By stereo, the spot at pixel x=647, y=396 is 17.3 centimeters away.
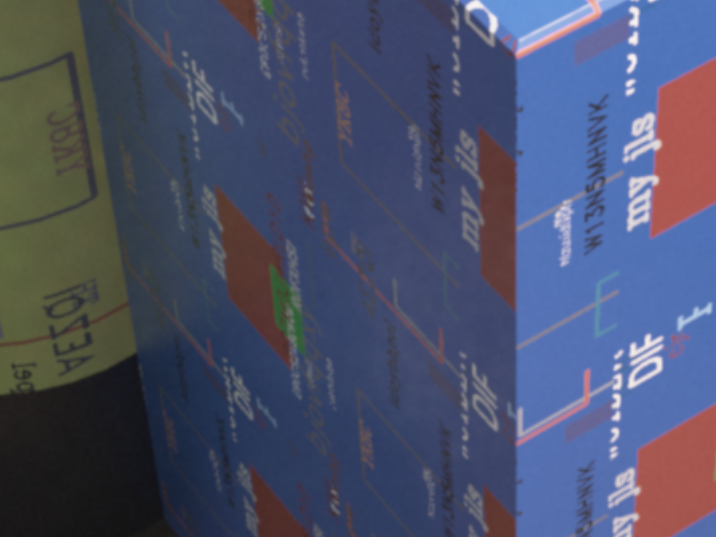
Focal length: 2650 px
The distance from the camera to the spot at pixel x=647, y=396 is 17.3 centimeters.
